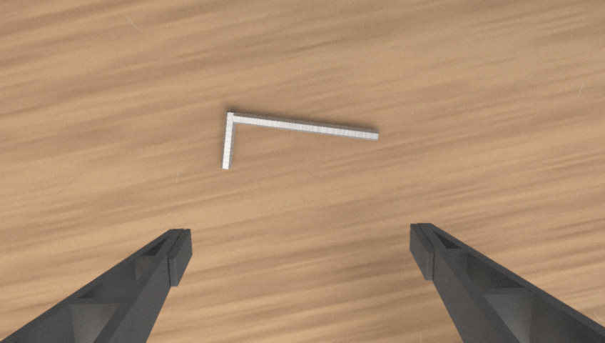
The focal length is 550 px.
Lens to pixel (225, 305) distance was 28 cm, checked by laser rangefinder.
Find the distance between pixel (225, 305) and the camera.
Based on your figure, 28 cm.
